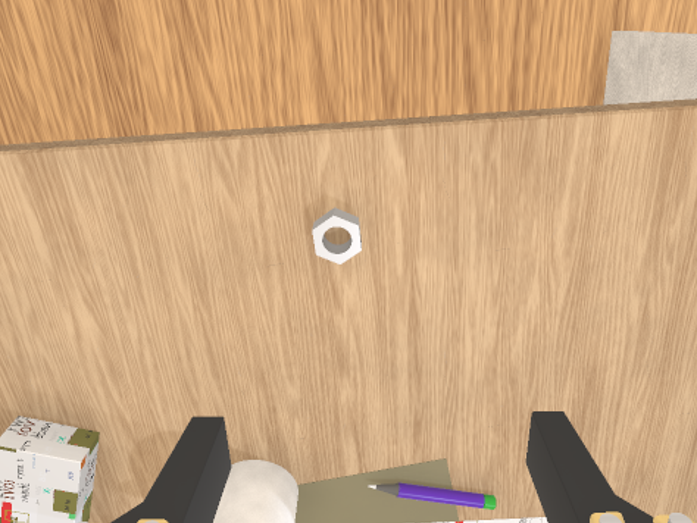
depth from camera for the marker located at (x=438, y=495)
About 48 cm.
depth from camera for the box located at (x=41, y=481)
The depth is 44 cm.
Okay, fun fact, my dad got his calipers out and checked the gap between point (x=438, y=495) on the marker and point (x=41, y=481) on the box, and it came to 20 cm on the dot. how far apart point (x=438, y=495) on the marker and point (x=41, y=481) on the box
Based on your figure, 20 cm.
